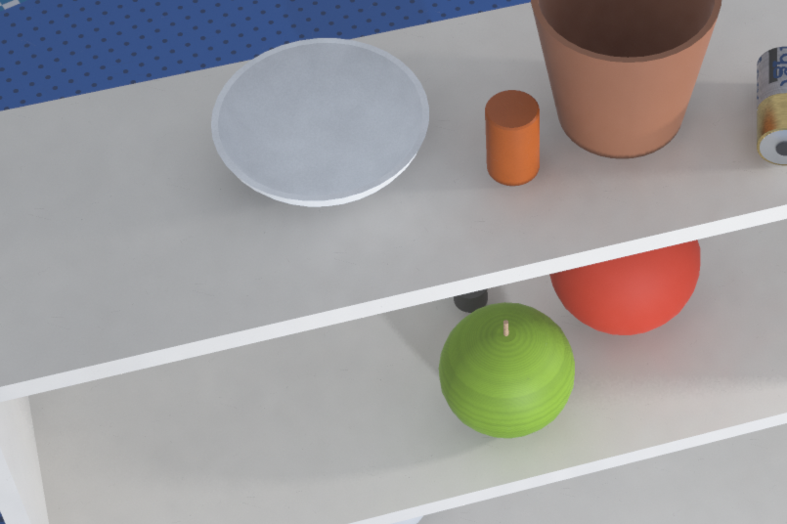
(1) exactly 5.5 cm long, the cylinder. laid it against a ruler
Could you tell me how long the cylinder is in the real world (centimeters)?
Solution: The answer is 5.5 cm.
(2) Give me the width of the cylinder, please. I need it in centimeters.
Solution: 2.9 cm
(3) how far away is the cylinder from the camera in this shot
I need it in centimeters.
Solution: The depth is 108.9 cm.
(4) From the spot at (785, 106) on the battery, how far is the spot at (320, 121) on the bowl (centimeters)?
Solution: I get 26.6 cm.
